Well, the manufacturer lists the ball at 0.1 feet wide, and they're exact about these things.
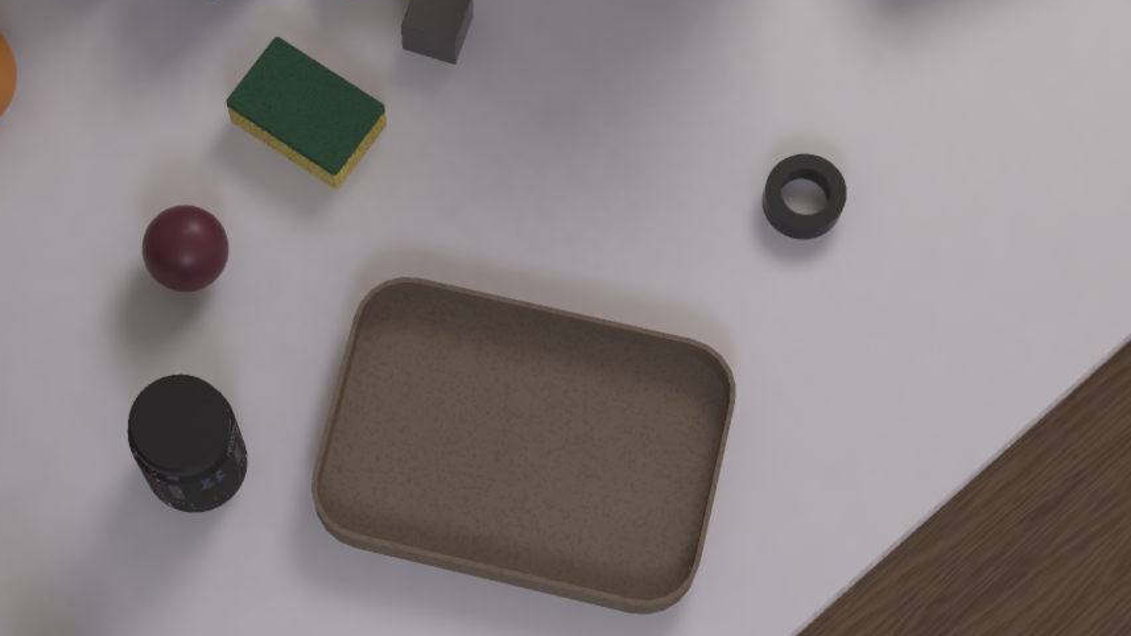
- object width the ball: 0.1 feet
